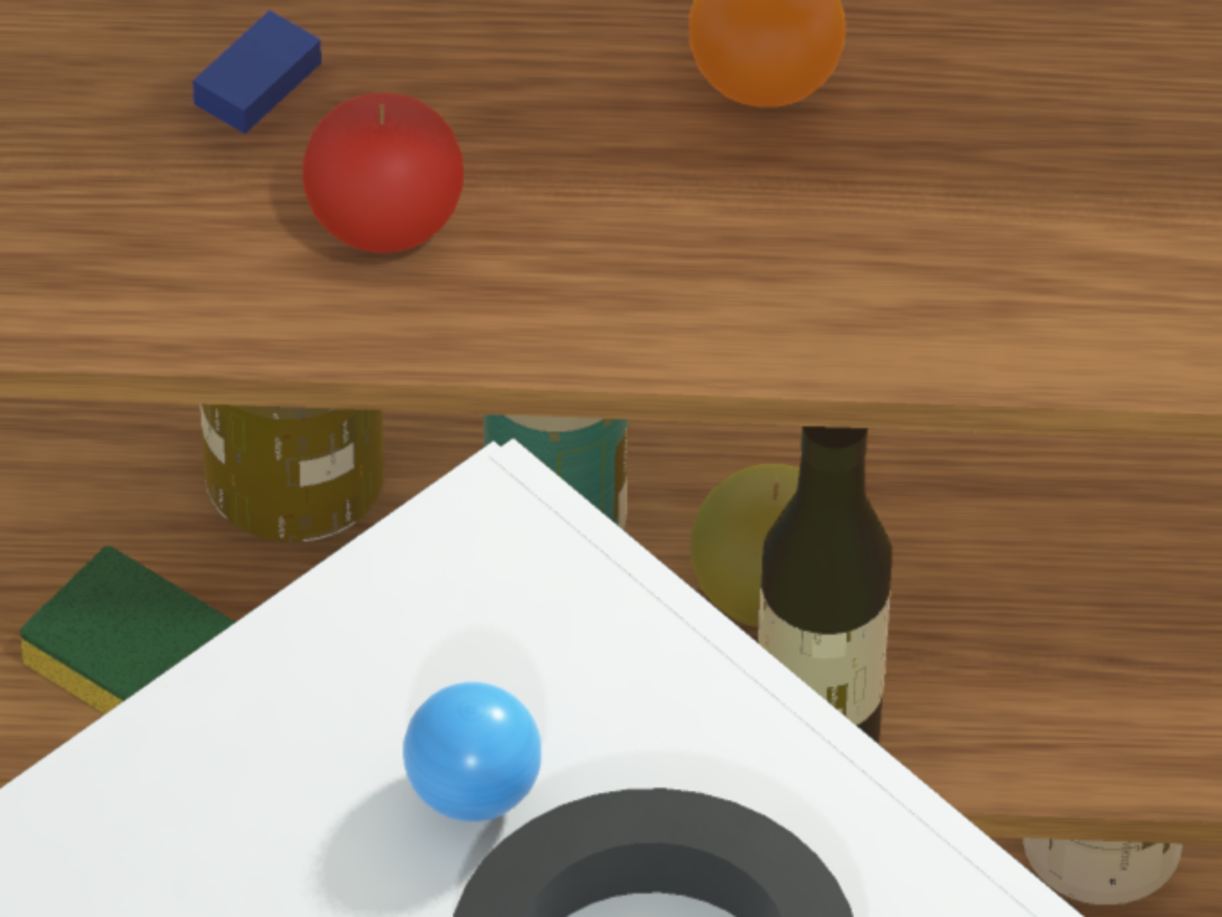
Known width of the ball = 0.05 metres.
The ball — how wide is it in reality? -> 0.05 metres
